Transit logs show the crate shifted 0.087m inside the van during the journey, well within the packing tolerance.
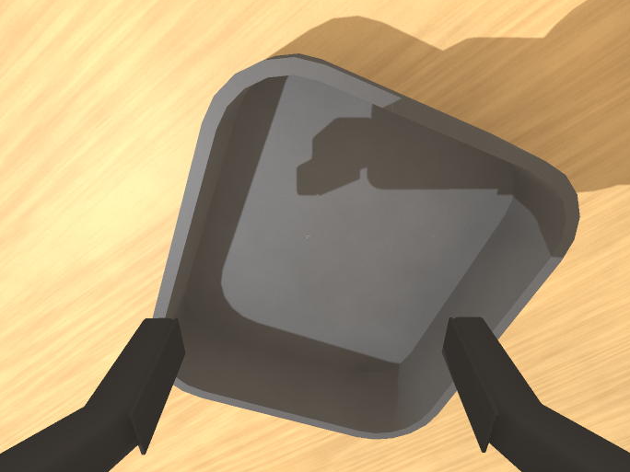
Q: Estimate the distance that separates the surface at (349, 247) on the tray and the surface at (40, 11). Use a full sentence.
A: The direct distance between the surface at (349, 247) on the tray and the surface at (40, 11) works out to 0.157m.
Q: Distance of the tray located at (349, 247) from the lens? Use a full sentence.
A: Relative to the camera, the tray located at (349, 247) sits at a depth of 0.186m.
